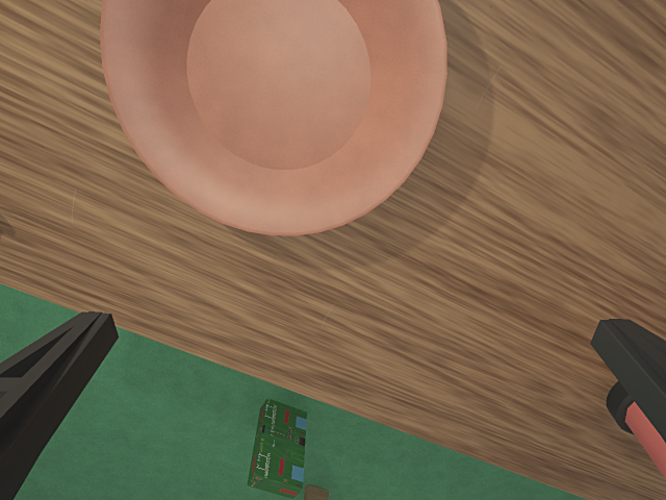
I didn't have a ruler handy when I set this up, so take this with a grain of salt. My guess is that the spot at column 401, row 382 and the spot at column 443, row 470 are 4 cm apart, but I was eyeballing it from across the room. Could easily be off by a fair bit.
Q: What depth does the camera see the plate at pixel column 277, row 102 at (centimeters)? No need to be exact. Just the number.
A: 27
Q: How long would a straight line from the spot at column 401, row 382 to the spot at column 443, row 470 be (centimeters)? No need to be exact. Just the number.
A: 168
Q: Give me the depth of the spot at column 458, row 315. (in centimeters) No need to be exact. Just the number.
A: 37
